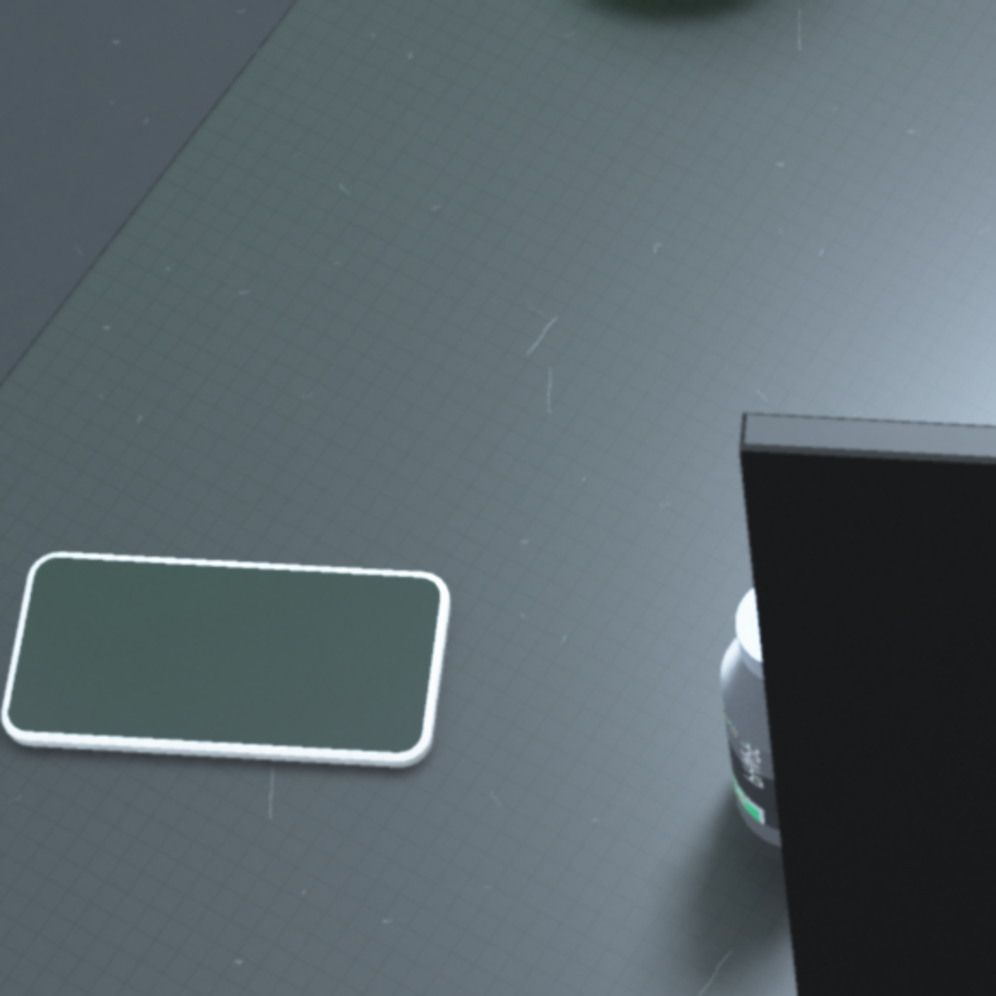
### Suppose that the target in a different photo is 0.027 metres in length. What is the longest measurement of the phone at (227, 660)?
0.145 metres

